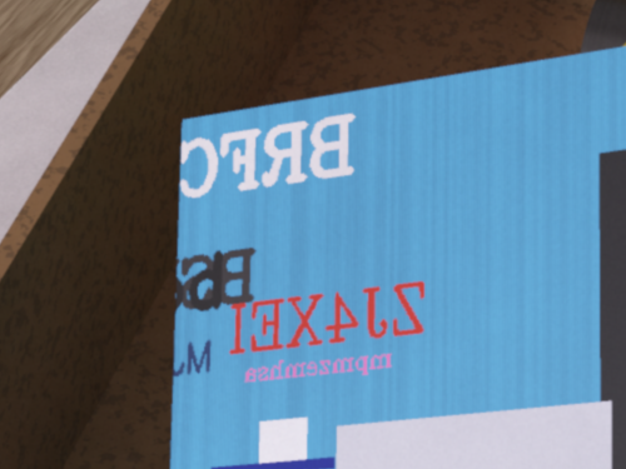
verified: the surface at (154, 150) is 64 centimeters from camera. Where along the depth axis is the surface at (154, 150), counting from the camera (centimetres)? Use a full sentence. The surface at (154, 150) has a depth from the camera of 64 centimeters.
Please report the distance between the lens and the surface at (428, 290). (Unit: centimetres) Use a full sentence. Measured from the camera, the surface at (428, 290) is 47.9 centimeters away.
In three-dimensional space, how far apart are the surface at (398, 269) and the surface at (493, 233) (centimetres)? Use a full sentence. The distance from the surface at (398, 269) to the surface at (493, 233) is 2 centimeters.
